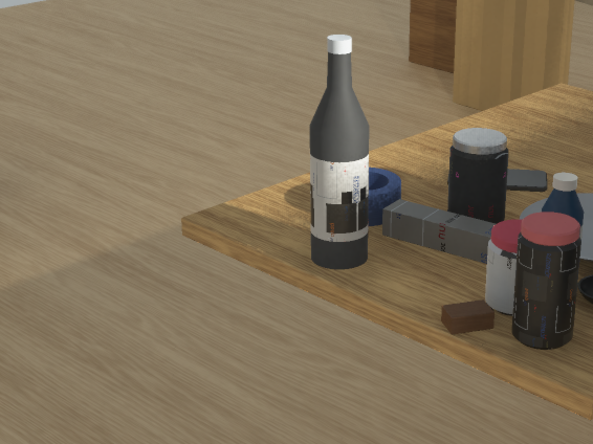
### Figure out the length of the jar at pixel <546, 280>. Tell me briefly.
The overall length of the jar at pixel <546, 280> works out to 0.16 metres.

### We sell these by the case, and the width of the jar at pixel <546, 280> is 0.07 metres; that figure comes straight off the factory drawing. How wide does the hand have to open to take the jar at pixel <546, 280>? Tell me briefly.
For the jar at pixel <546, 280>, the width is 0.07 metres.

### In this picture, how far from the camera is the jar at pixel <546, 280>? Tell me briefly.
Along the camera's viewing axis, the jar at pixel <546, 280> is 1.38 metres out.

